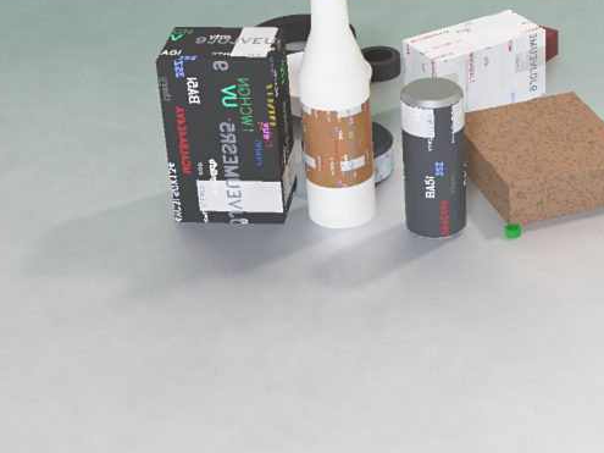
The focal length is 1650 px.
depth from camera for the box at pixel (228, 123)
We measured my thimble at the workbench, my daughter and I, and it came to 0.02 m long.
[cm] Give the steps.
Actual size ~ 17.1 cm
Edge pixels: (218, 27), (234, 222)
Apparent size = sqrt((234 - 218)**2 + (222 - 27)**2) = 196 px
Depth = focal length * actual size / apparent size = 1650 * 17.1 / 196 = 144.0 cm
